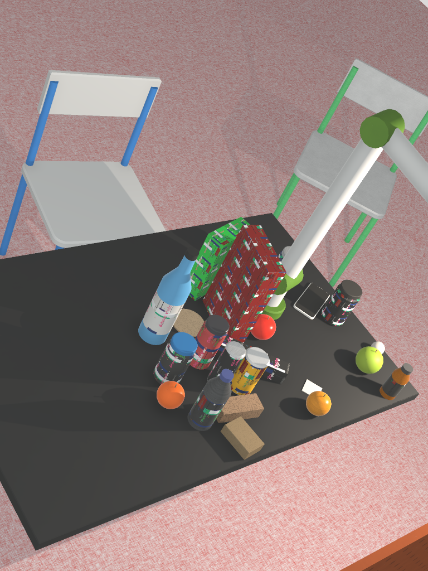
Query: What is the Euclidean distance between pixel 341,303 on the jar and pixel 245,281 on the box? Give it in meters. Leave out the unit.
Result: 0.39
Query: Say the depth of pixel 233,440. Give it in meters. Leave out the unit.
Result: 2.13
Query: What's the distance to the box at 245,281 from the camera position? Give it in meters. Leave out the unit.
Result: 2.26
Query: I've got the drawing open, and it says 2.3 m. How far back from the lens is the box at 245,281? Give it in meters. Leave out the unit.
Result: 2.3
